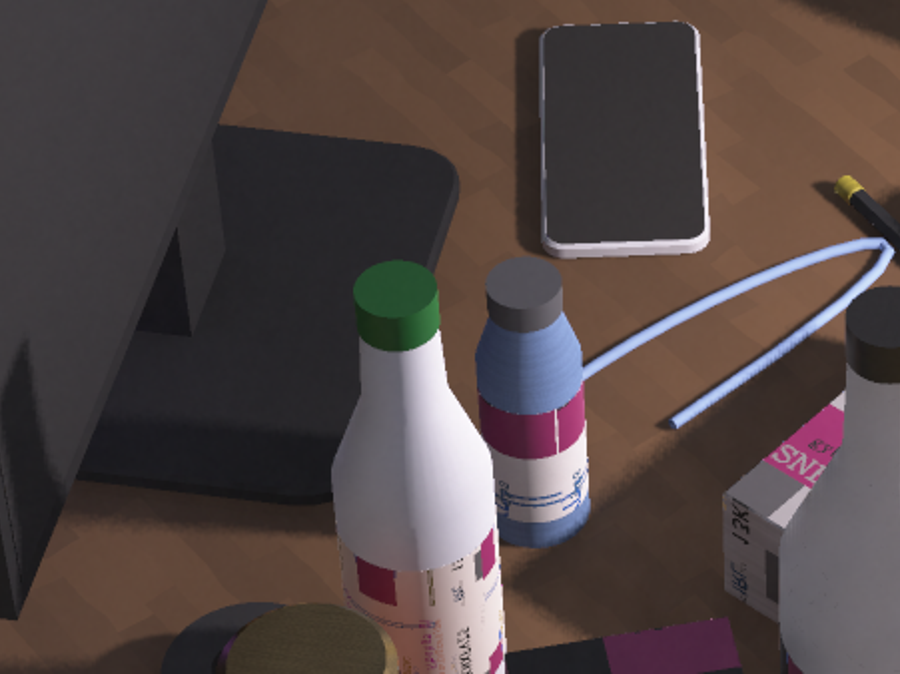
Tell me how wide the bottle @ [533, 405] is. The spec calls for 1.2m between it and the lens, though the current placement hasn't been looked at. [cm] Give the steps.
Depth ≈ 176.2 cm
Endpoints: (480, 405), (583, 399)
Size in pixels = √((583 - 480)² + (405 - 399)²) = 103 px
Focal length ≈ 4420 px
Actual size = depth · size in pixels / focal length = 176.2 · 103 / 4420 = 4.1 cm
